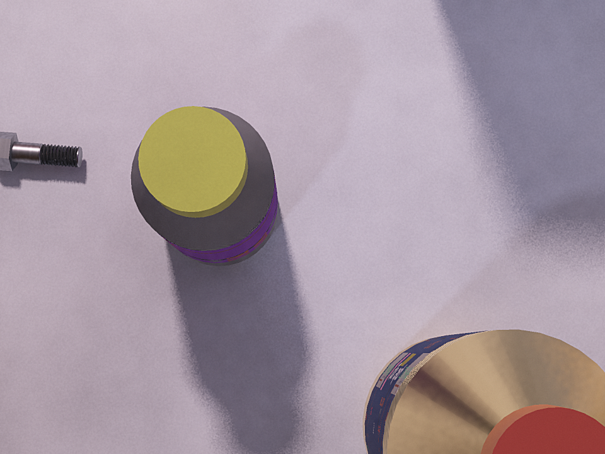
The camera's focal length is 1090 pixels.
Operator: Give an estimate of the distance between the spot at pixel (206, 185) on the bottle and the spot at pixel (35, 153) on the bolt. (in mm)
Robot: Roughly 119 millimetres.
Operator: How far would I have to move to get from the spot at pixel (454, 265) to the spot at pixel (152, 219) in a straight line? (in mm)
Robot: They're about 127 millimetres apart.
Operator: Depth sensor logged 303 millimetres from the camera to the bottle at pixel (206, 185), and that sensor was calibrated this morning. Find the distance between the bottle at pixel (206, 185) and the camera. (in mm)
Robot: 303 millimetres from the camera.
